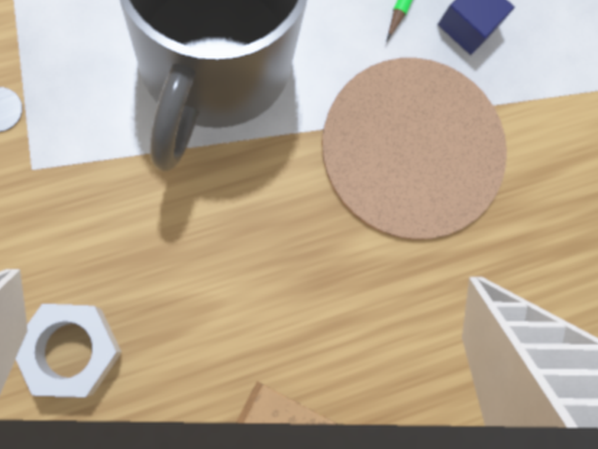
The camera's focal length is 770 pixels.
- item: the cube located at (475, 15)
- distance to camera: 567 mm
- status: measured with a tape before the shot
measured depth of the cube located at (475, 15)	567 mm
